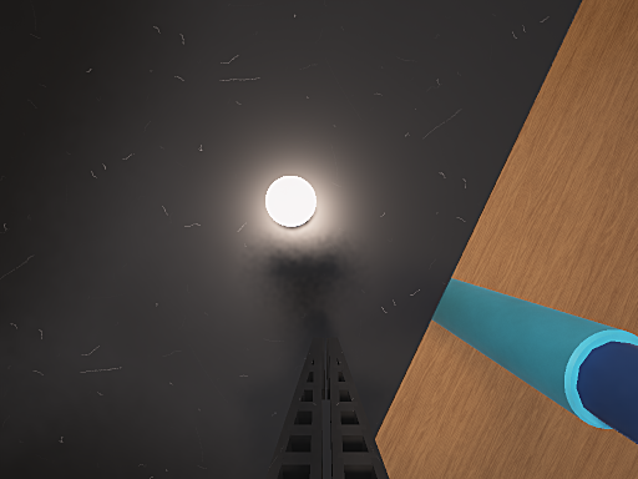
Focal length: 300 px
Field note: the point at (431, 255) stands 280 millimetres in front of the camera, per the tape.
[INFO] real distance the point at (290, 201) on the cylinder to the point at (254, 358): 148 millimetres.
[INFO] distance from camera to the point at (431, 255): 280 millimetres.
